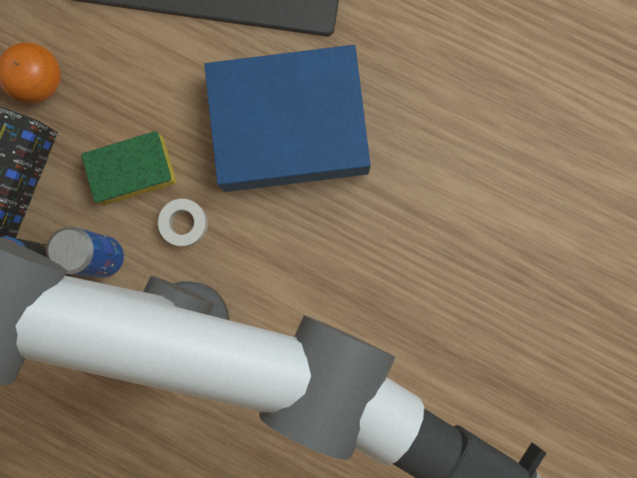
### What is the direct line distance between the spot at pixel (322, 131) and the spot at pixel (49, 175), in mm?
362

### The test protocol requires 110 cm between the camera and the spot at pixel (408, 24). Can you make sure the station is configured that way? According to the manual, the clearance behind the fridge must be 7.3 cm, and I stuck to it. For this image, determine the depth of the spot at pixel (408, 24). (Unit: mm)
1012

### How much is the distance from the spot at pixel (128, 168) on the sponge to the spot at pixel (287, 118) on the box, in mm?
209

